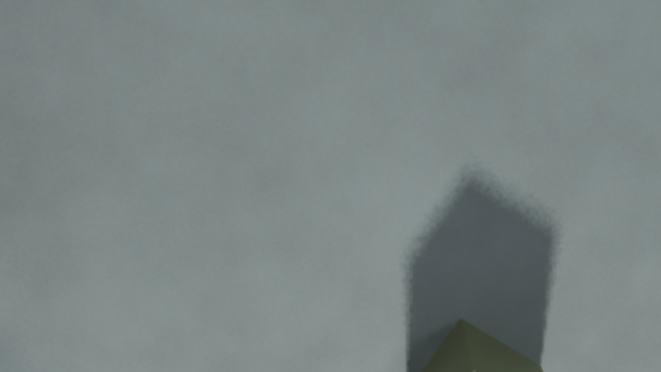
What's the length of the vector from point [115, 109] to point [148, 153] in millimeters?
17 mm

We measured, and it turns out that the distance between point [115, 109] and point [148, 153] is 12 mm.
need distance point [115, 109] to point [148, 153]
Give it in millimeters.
12 mm

